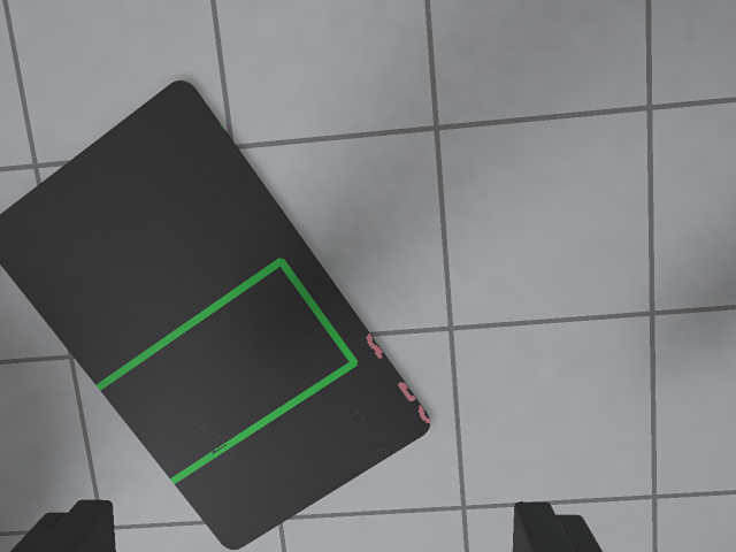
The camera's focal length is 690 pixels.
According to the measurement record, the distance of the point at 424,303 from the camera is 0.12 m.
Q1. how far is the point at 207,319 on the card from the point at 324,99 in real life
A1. 0.043 m

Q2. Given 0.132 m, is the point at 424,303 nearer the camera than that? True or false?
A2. true

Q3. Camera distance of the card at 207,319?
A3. 0.122 m

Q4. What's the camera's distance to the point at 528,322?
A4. 0.12 m

